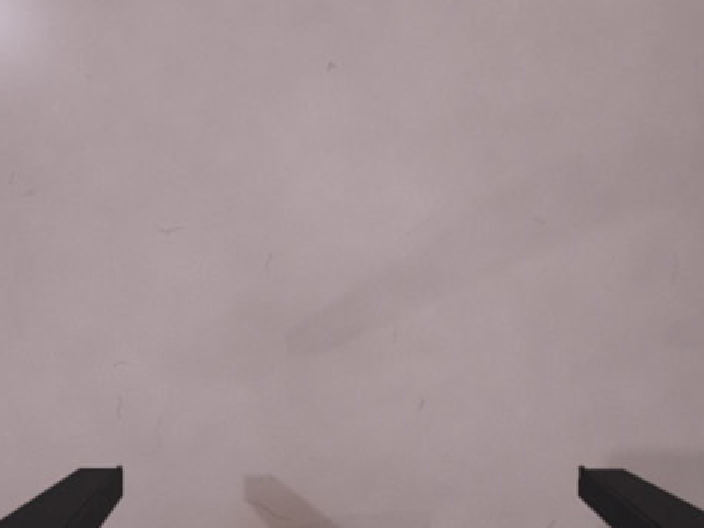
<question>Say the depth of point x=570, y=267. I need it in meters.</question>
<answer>The distance between the lens and point x=570, y=267 is 0.18 m.</answer>
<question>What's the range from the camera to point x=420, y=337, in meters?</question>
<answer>Point x=420, y=337 has a depth from the camera of 0.17 m.</answer>
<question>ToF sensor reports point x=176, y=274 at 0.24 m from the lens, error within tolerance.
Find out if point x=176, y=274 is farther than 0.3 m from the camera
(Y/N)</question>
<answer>N</answer>
